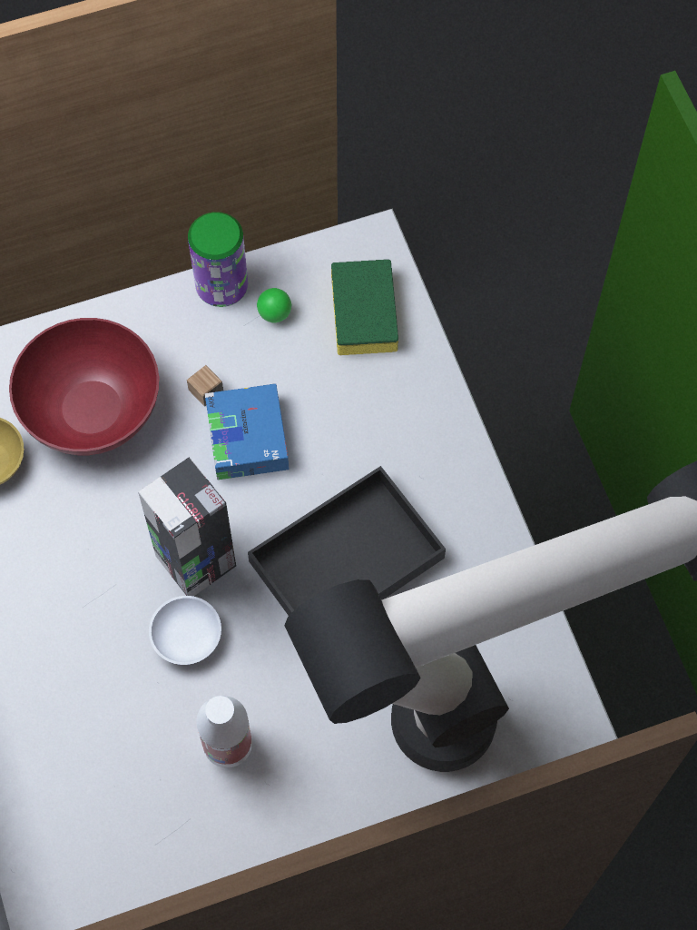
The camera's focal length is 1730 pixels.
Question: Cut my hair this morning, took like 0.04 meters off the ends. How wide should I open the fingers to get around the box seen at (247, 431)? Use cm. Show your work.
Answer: Distance from the camera: about 204.1 cm
Opposite edges: (210, 436), (282, 426)
Apparent size = sqrt((282 - 210)^2 + (436 - 426)^2) = 73 px
True size = distance from the camera * apparent size / focal length = 204.1 * 73 / 1730 = 8.6 cm
